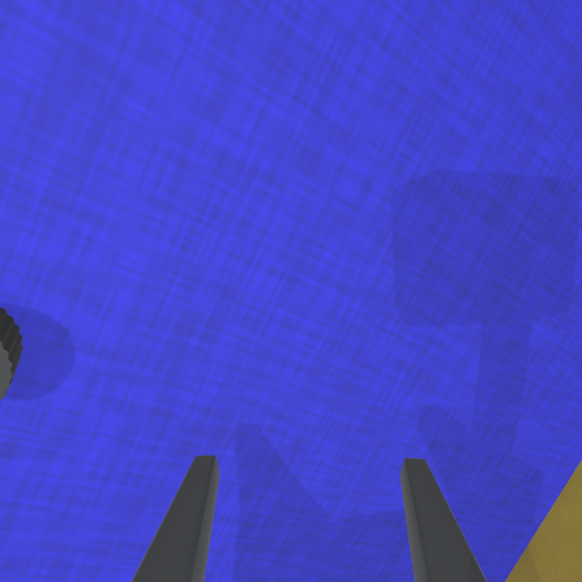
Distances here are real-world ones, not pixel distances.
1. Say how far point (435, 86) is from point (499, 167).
3.7 centimeters.
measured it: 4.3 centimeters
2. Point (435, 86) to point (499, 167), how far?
4.3 centimeters.
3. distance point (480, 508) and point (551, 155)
17.8 centimeters.
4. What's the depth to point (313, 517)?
20.1 centimeters.
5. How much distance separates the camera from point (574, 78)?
18.6 centimeters.
